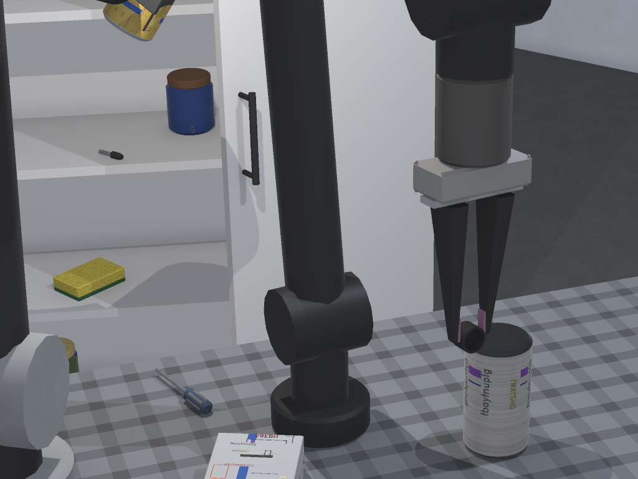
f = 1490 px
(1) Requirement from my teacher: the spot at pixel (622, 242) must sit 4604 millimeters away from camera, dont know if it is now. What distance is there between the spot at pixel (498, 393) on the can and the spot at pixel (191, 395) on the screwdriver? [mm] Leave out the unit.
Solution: 337
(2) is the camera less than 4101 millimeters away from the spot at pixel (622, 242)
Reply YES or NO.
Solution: YES.
